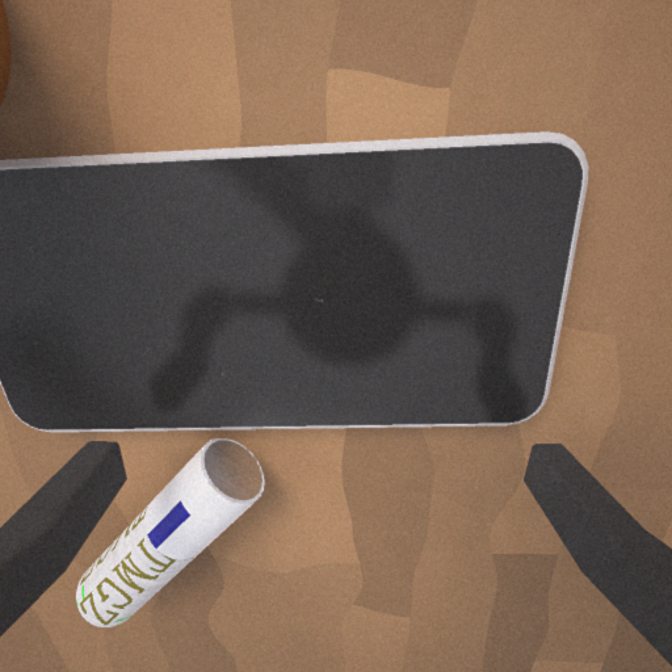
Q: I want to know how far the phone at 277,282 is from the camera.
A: 9.2 cm
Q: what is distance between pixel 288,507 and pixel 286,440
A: 2.6 cm
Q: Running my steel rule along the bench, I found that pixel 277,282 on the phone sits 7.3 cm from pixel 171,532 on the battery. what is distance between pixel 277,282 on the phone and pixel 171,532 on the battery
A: 7.3 cm
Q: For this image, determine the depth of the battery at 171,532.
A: 10.6 cm
